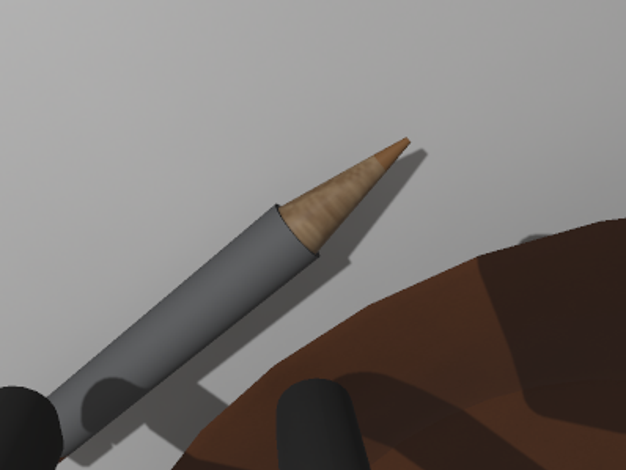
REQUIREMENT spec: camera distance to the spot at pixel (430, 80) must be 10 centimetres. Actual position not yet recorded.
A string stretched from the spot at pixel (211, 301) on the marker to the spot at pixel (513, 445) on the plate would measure 9 centimetres.
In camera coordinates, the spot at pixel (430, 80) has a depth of 11 centimetres.
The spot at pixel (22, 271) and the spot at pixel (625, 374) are 15 centimetres apart.
